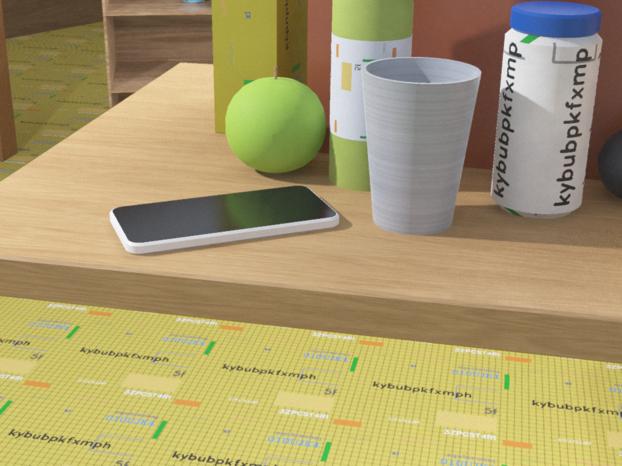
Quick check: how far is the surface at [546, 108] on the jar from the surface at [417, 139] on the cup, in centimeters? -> 9.8 centimeters
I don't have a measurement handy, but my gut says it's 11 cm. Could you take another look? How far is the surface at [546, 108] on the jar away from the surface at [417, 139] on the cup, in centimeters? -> 9.8 centimeters
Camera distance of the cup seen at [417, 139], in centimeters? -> 62.2 centimeters
